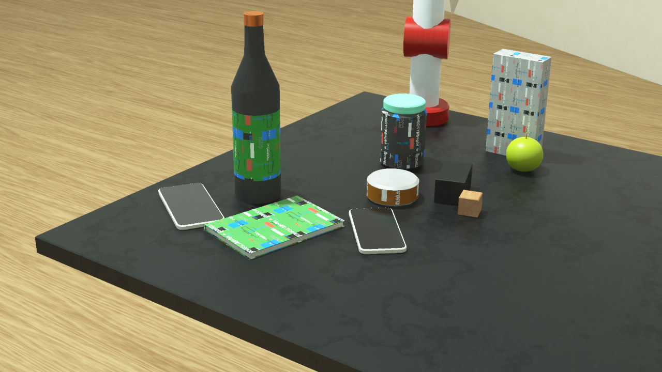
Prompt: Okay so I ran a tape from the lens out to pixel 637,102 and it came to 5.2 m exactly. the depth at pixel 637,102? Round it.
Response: 5.2 m

